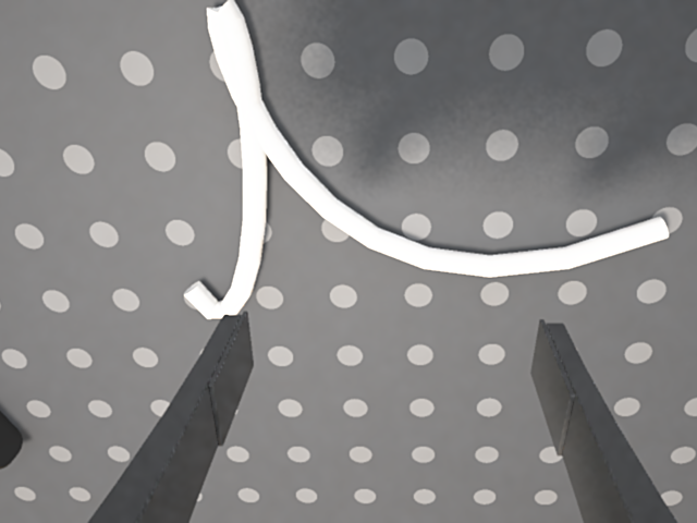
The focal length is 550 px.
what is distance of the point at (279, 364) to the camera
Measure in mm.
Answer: 199
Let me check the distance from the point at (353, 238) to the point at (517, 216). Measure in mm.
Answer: 50
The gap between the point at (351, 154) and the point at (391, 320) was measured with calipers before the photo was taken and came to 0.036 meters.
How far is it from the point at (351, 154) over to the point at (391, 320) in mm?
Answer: 36
